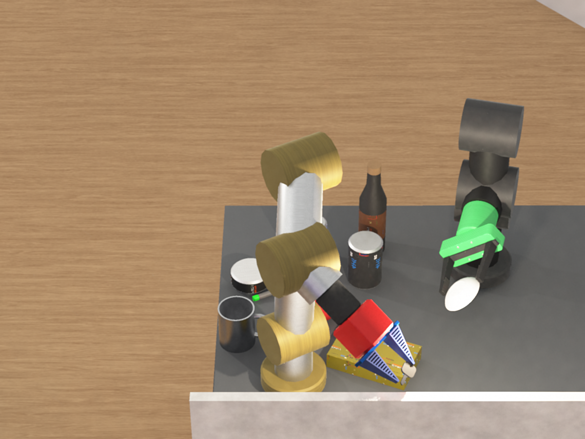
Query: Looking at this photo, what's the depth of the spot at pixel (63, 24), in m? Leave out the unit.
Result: 5.77
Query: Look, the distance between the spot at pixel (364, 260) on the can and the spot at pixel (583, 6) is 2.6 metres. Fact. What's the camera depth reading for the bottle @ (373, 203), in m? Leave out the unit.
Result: 2.92
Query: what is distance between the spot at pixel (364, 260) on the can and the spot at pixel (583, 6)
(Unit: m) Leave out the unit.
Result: 2.6
